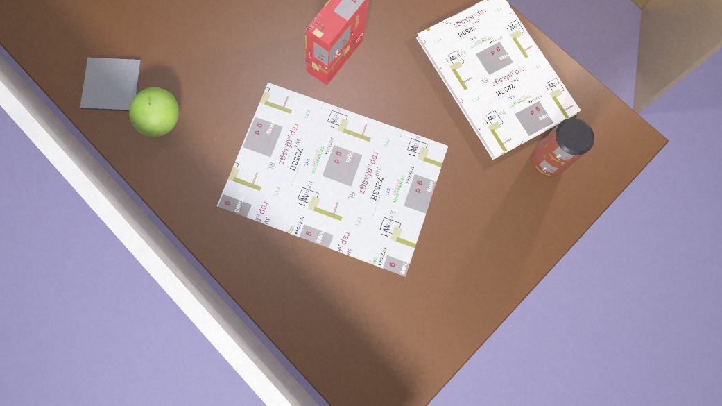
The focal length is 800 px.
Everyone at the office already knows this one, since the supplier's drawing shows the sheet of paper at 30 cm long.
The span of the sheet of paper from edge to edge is 21.2 cm.
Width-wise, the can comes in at 5 cm.
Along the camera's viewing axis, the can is 111 cm out.
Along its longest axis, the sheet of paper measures 30 cm.
